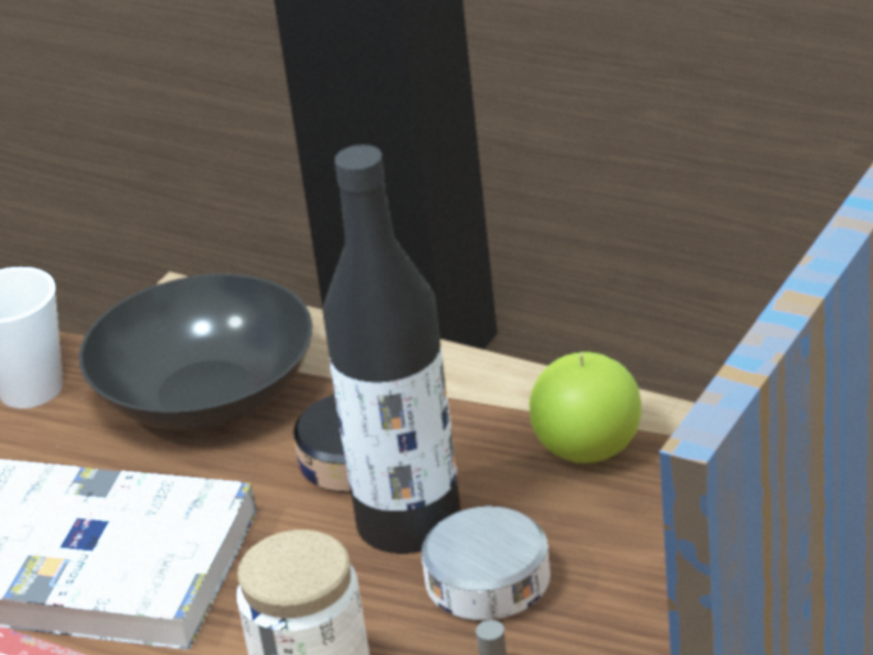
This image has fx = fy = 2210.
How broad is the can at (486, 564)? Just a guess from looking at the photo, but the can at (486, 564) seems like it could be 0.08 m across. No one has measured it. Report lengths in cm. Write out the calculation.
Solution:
Distance from the camera ~ 147.9 cm
Endpoints: (423, 570), (547, 556)
Size in pixels = sqrt((547 - 423)**2 + (570 - 556)**2) = 125 px
Actual size = distance from the camera * size in pixels / focal length = 147.9 * 125 / 2210 = 8.4 cm
